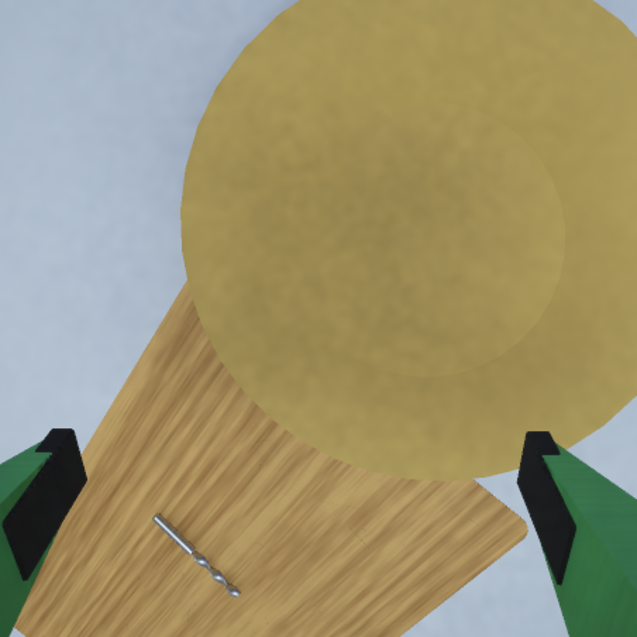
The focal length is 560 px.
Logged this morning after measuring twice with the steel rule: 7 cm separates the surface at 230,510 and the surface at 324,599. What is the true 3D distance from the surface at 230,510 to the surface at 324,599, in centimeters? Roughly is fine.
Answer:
7 cm
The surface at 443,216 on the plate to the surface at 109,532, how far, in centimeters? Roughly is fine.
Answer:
26 cm
